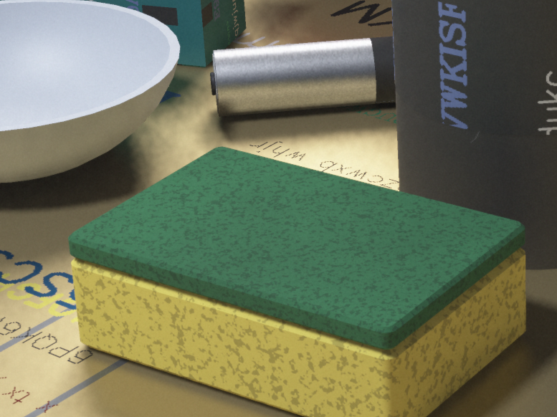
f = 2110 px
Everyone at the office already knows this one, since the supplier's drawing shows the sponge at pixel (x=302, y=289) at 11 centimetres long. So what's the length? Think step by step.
Actual span = 11.0 cm (from the question)
Answer: 11.0 cm
